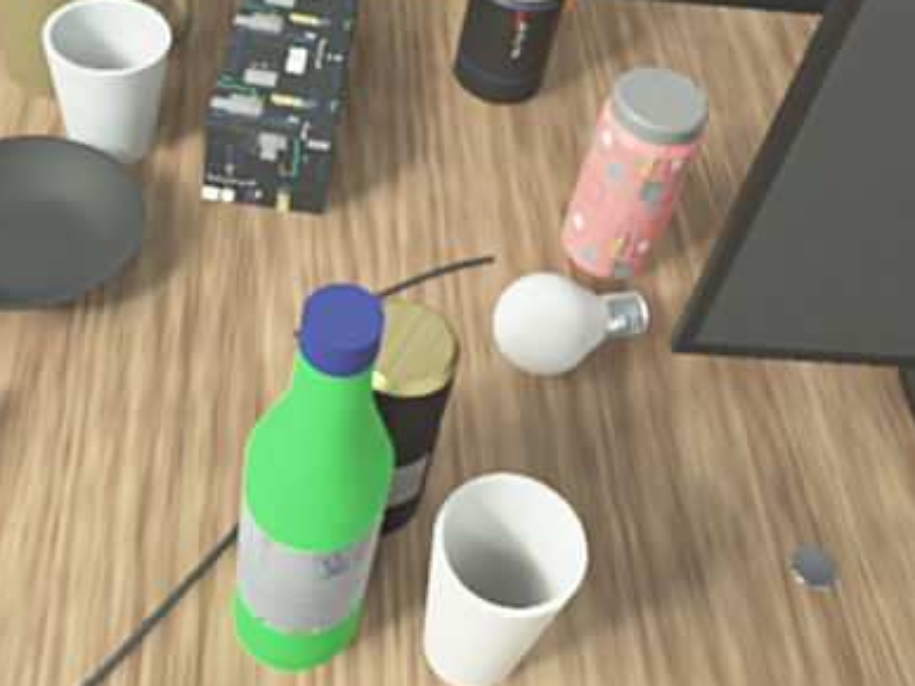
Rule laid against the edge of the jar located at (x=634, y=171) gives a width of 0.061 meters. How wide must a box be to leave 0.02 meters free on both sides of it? 0.101 meters
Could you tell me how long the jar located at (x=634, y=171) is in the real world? 0.145 meters
